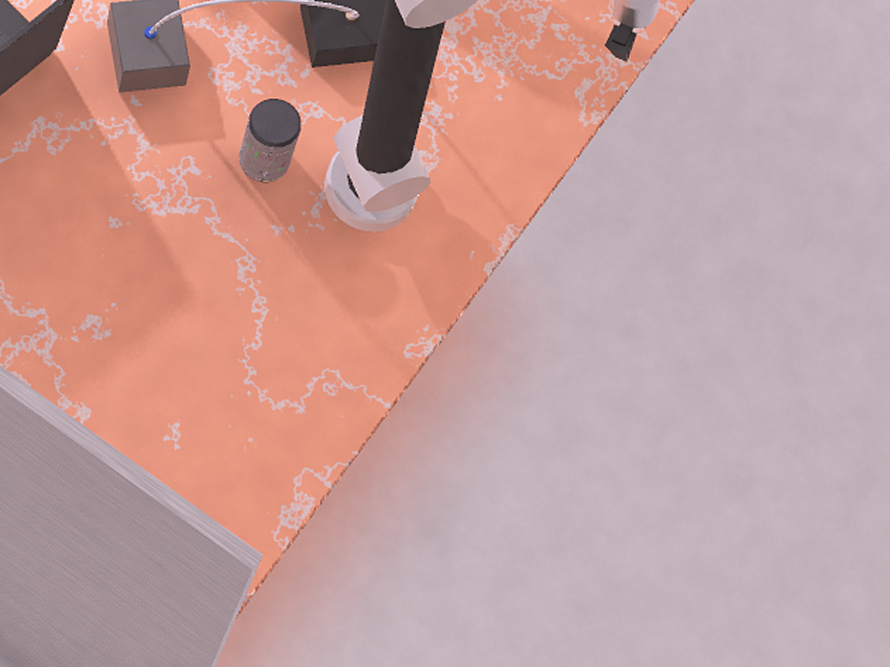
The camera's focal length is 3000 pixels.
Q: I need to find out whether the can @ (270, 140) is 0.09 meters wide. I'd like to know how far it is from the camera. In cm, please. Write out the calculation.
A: True span ≈ 6.3 cm
Opposite edges: (245, 132), (294, 148)
Apparent span = √((294 - 245)² + (148 - 132)²) = 52 px
Depth = focal length · true span / apparent span = 3000 · 6.3 / 52 = 363.5 cm
